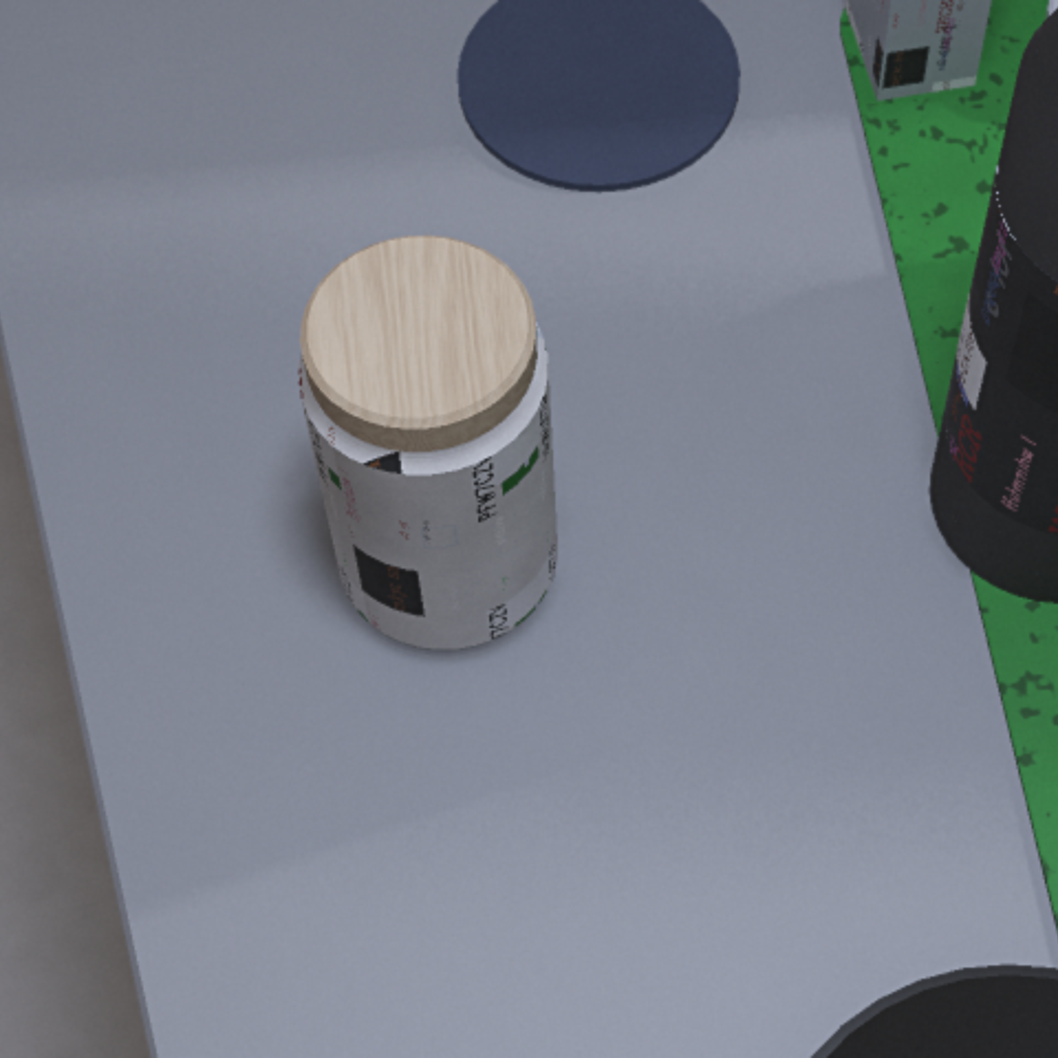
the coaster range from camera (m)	0.8
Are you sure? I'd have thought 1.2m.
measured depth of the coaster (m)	0.8
